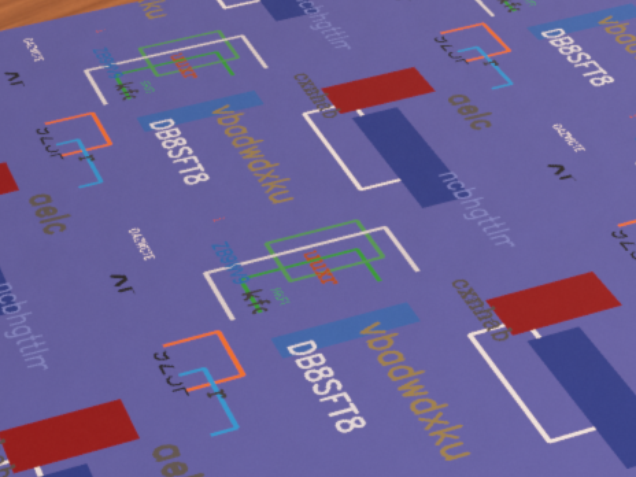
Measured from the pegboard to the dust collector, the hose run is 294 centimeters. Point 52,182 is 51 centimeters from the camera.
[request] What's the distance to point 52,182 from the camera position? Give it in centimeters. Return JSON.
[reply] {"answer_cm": 51}
